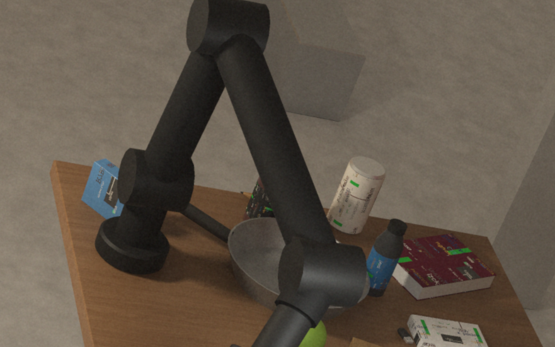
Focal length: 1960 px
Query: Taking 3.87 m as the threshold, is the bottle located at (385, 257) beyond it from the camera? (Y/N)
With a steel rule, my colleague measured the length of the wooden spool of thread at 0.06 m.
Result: N
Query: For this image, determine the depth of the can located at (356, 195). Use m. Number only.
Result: 3.28
